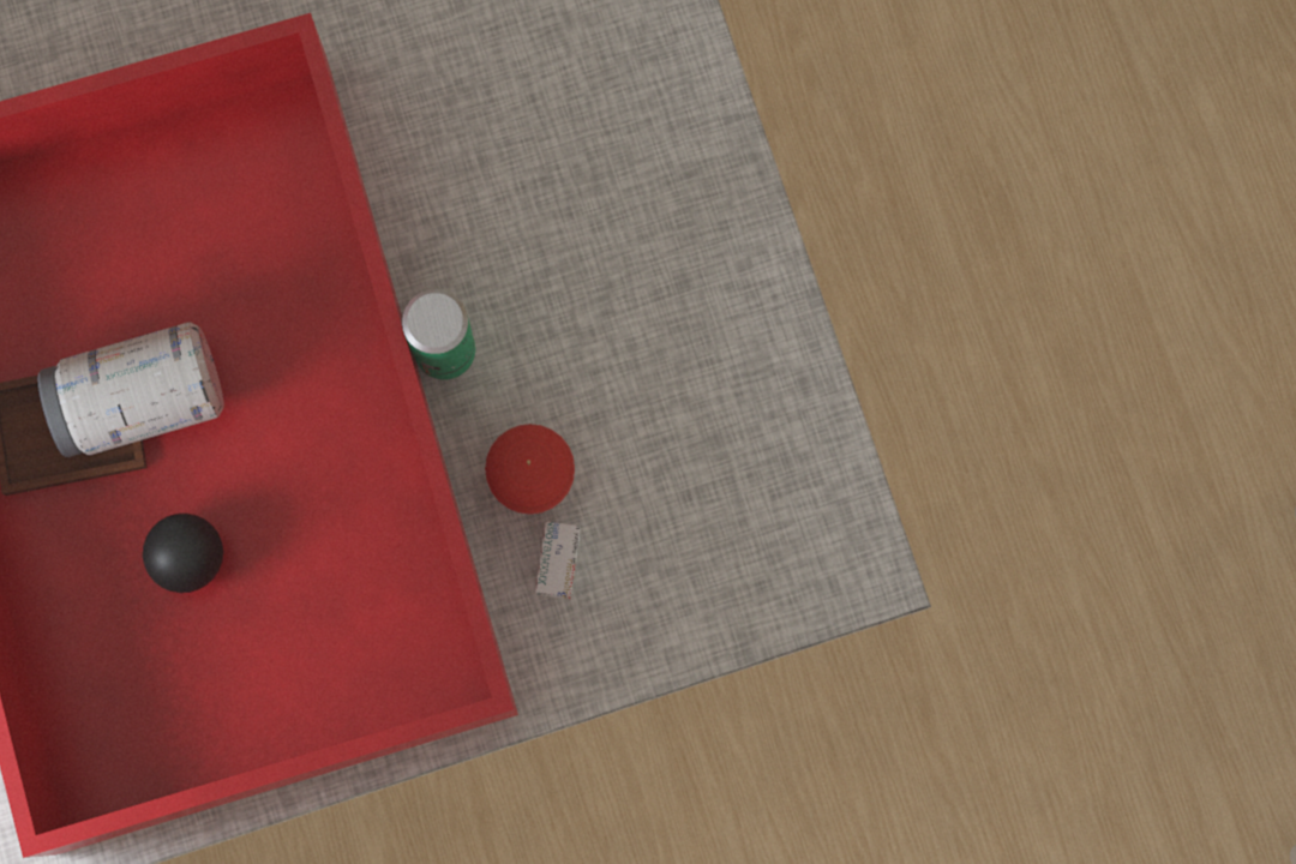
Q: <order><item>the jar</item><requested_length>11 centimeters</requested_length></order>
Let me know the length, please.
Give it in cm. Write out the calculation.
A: Distance: about 203.0 cm
Edges: (46, 415), (214, 366)
Size in pixels = sqrt((214 - 46)^2 + (415 - 366)^2) = 175 px
Focal length: about 2470 px
Physical size = distance * size in pixels / focal length = 203.0 * 175 / 2470 = 14.4 cm
